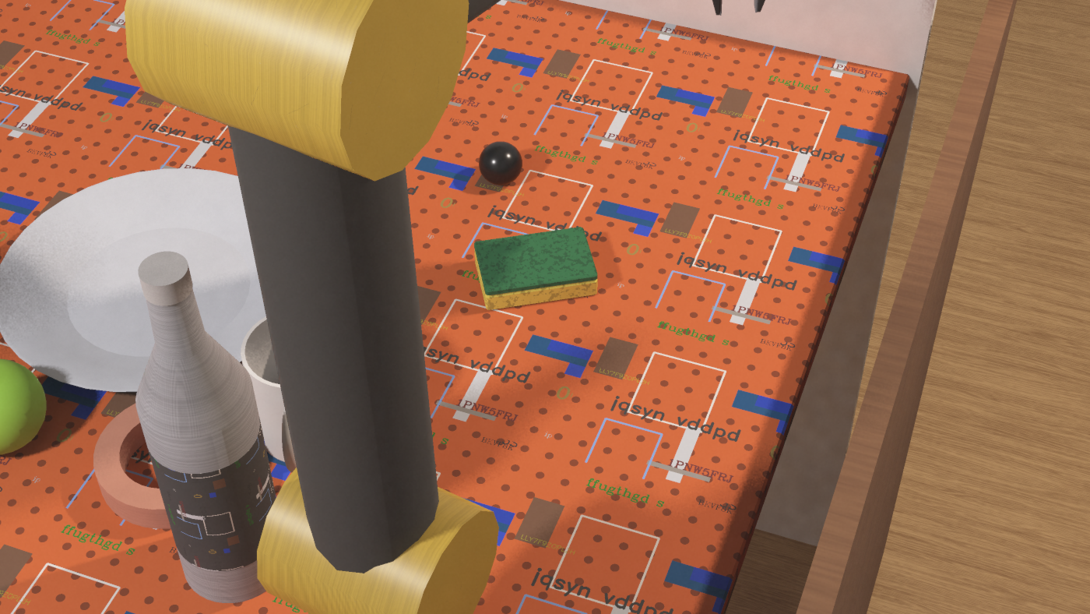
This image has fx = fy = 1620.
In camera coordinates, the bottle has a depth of 103.8 centimeters.
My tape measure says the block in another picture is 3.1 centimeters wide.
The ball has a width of 3.9 centimeters.
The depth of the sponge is 137 centimeters.
